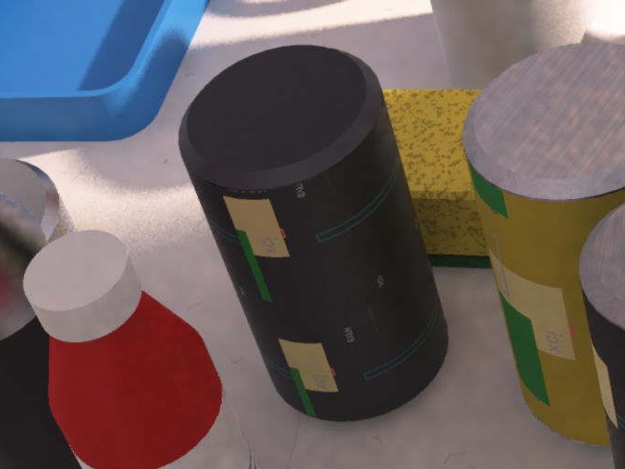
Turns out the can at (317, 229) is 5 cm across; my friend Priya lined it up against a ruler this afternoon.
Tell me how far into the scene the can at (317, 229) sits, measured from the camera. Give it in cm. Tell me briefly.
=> 40.5 cm.
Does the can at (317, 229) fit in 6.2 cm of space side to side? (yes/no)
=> yes
